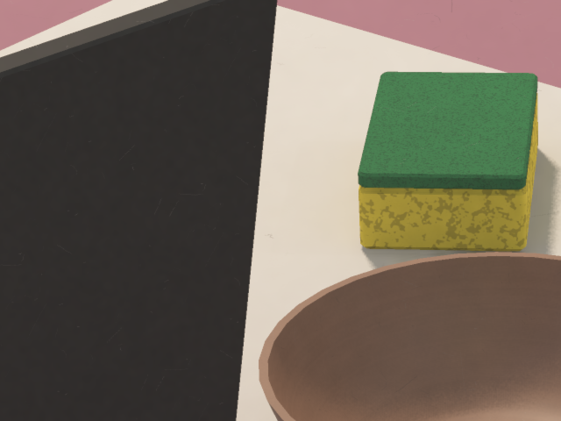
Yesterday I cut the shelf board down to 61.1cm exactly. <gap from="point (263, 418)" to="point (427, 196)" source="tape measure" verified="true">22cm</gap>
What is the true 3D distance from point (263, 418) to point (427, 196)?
22cm
